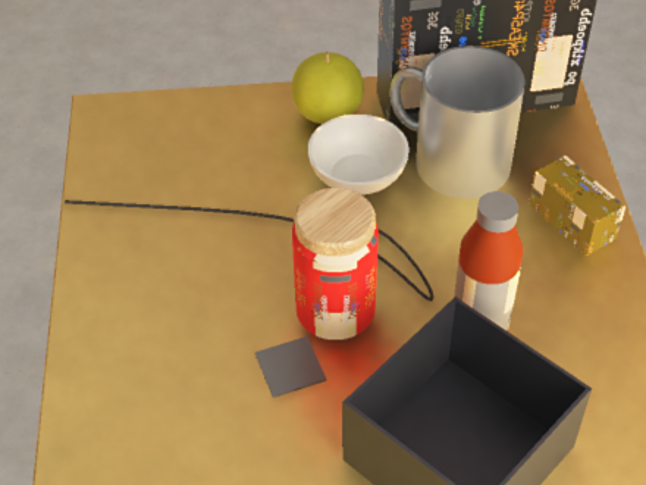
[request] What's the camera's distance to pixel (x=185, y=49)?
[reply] about 262.7 centimeters
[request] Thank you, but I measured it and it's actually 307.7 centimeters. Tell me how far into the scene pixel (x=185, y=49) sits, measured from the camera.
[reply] 307.7 centimeters
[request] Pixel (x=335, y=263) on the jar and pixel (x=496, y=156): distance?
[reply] about 27.4 centimeters
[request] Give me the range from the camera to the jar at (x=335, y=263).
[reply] about 98.3 centimeters
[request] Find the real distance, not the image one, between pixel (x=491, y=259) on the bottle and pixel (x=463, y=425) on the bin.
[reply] about 16.1 centimeters
